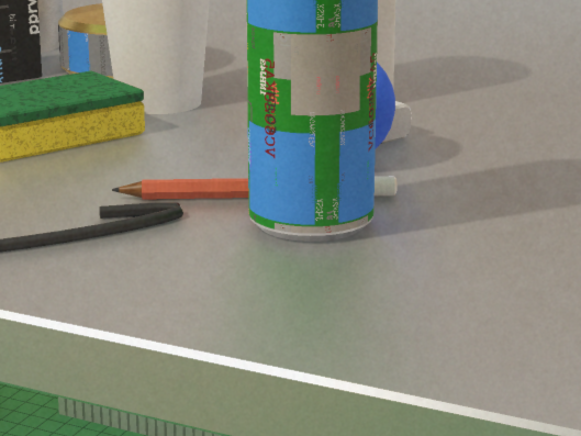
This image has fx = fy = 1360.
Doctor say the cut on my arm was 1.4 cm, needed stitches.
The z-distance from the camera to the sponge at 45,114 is 67 cm.
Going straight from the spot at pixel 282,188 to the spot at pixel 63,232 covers 9 cm.
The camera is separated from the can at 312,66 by 53 cm.
